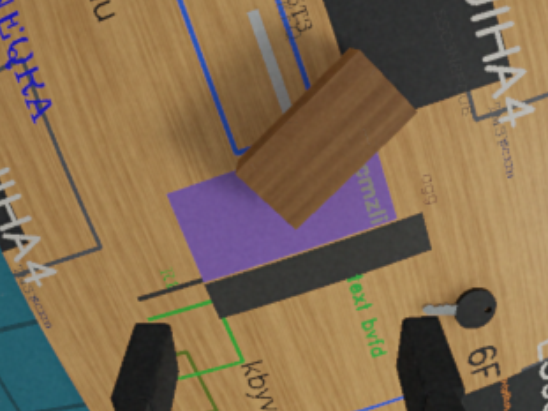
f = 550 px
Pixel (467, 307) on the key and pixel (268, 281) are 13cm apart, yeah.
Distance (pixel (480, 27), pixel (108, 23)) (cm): 21
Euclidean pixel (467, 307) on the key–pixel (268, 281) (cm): 13
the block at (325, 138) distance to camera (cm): 27.3
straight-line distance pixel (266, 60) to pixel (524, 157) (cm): 16.6
